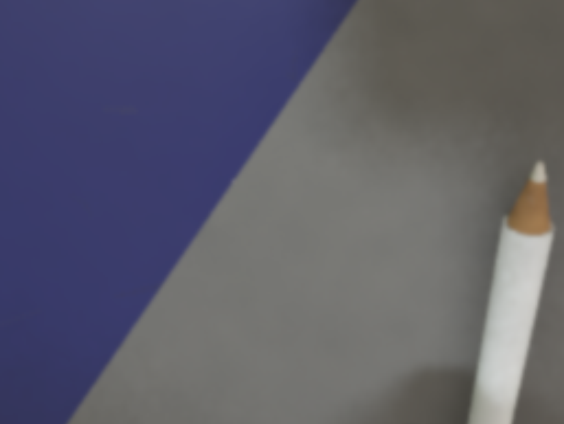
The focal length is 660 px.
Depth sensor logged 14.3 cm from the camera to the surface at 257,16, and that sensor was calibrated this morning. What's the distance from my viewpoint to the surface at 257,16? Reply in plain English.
Along the camera's viewing axis, the surface at 257,16 is 14.3 cm out.
